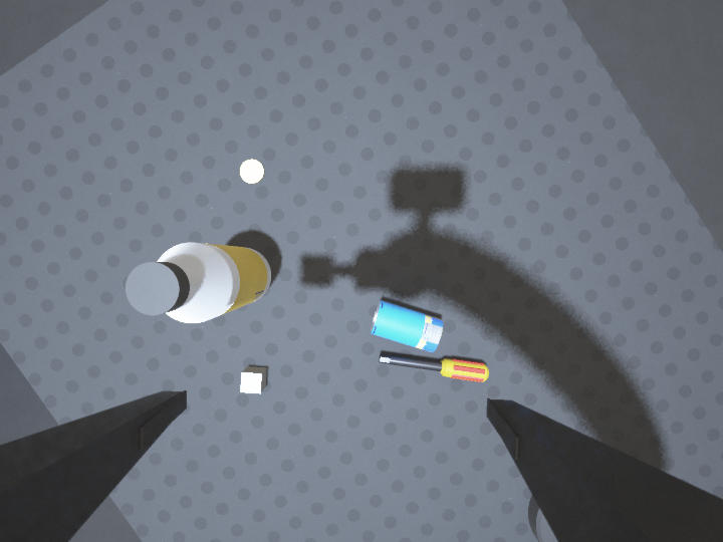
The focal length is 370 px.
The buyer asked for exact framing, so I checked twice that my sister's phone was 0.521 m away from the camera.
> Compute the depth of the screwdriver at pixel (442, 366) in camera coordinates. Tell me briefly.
0.355 m or so.
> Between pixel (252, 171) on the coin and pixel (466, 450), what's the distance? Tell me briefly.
Estimated: 0.349 m.
